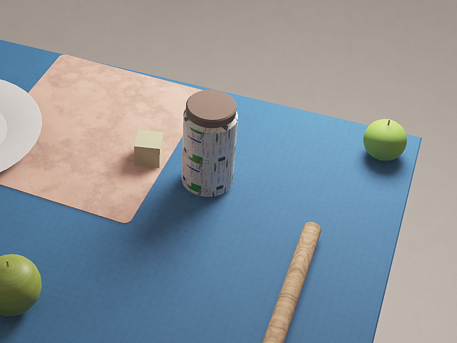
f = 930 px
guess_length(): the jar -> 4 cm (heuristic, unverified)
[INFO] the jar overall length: 16 cm
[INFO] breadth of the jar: 7 cm
